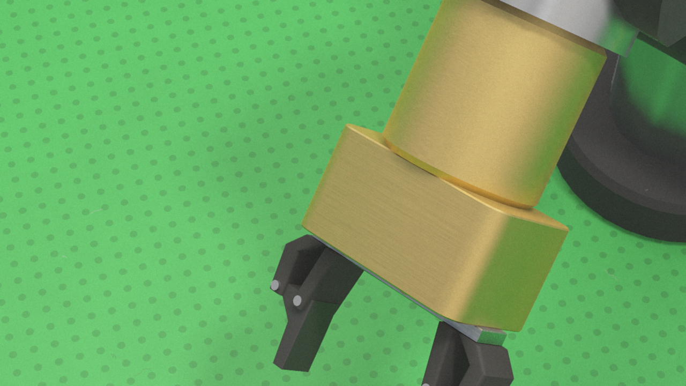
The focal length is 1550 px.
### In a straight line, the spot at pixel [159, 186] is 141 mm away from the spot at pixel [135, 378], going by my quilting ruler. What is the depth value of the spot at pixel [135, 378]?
approximately 931 mm

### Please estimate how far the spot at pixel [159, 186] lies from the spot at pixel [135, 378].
141 mm

